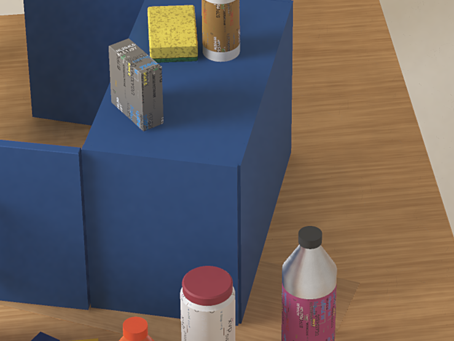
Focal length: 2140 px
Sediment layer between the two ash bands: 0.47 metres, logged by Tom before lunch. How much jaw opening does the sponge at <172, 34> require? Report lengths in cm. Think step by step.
Depth ≈ 285.5 cm
Opposite edges: (148, 34), (196, 32)
Size in the image = √((196 − 148)² + (34 − 32)²) = 48 px
Physical size = depth × size in the image ÷ focal length = 285.5 × 48 ÷ 2140 = 6.4 cm
